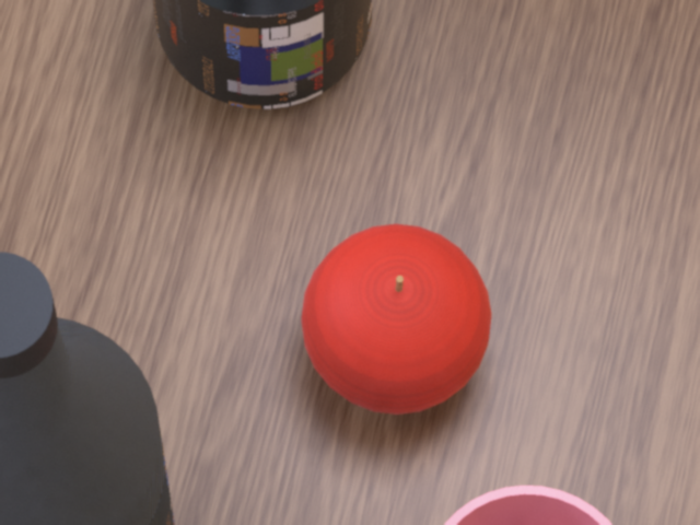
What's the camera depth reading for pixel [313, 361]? It's 1074 mm away.
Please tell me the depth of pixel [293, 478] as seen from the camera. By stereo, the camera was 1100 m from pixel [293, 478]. I think there's been a mix-up: it looks like 1092 mm, not 1100 m.
